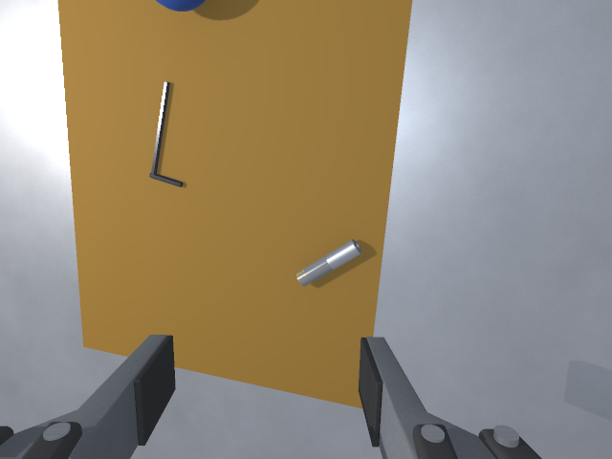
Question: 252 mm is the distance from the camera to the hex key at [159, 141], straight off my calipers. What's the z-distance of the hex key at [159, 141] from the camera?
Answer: 252 mm

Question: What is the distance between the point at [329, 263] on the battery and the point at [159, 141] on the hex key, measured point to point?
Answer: 140 mm

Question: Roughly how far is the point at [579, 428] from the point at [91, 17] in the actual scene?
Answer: 405 mm

